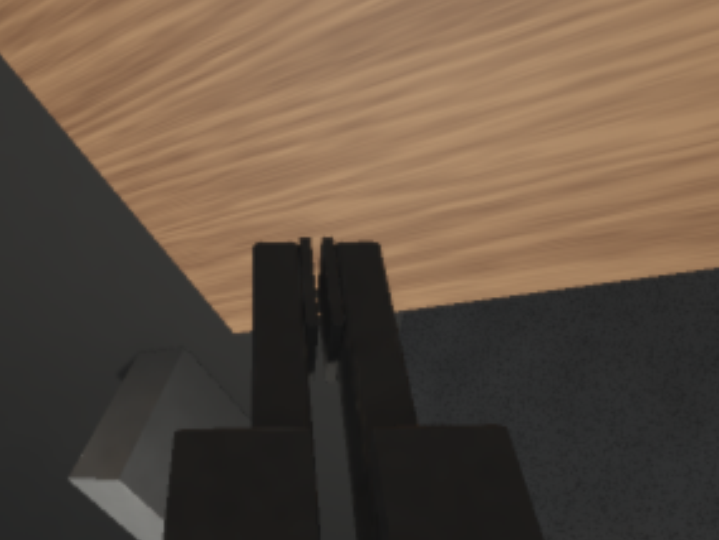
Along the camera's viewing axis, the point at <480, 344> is 72.2 cm out.
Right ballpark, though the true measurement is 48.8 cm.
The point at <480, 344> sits 48.8 cm from the camera.
